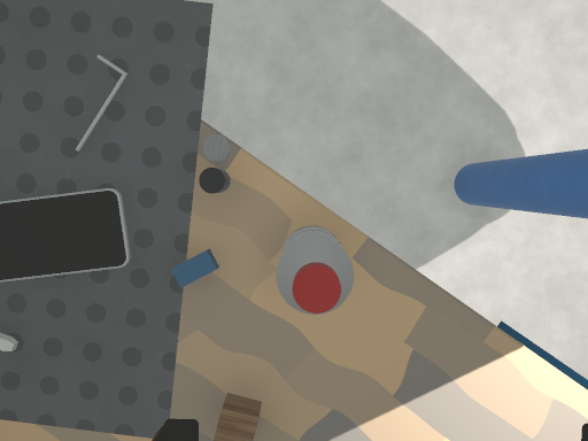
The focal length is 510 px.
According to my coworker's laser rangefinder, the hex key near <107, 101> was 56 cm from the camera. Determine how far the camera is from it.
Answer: The depth is 56 cm.
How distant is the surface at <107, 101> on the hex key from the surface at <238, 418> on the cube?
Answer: I get 38 cm.
